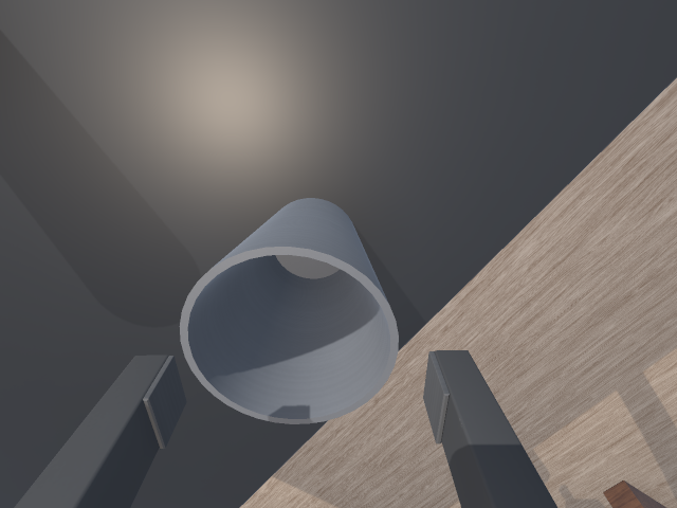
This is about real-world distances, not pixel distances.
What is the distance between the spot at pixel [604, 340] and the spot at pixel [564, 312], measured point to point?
It's about 21 centimetres.

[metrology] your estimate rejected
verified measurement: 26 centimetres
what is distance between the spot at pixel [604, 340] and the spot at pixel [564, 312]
The stated value is 26 centimetres.

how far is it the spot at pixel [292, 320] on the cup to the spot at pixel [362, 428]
It comes to 180.9 centimetres.

